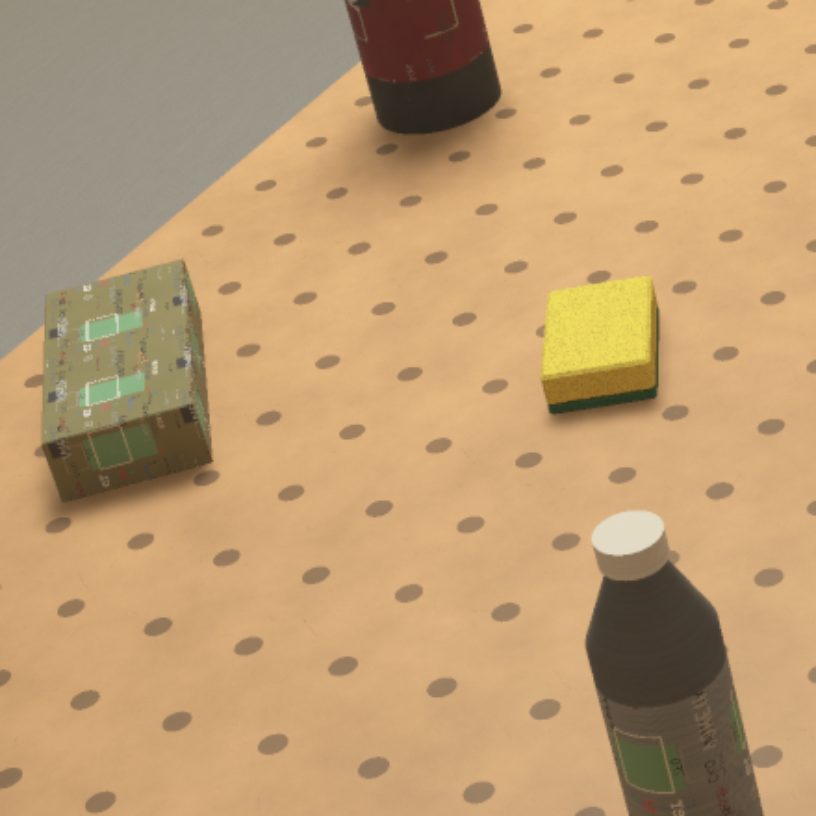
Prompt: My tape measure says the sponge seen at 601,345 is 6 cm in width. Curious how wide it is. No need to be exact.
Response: 6 cm.

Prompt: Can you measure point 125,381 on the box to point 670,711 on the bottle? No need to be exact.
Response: 51 cm.

